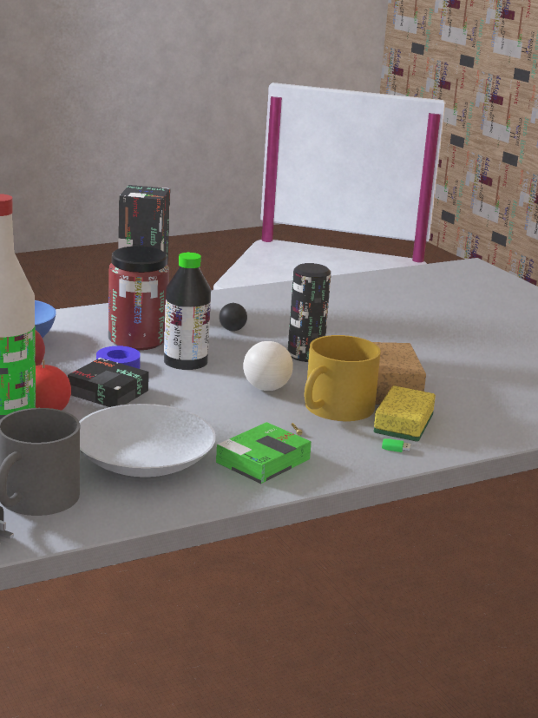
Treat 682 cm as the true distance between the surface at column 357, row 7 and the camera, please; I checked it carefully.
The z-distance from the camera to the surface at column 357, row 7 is 682 cm.
